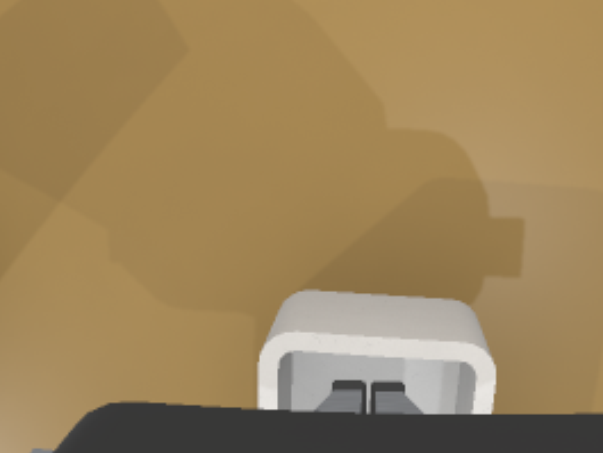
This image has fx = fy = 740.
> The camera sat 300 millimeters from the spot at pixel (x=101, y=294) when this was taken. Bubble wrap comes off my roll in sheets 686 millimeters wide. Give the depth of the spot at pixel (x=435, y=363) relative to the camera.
286 millimeters
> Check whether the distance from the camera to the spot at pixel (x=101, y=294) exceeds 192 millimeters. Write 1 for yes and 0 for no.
1
